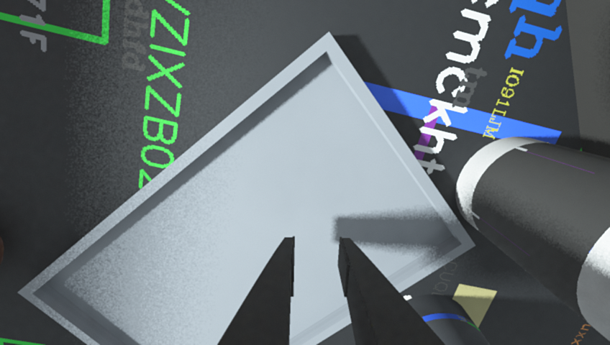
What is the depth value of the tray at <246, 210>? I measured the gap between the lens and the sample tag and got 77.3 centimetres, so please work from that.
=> 15.4 centimetres
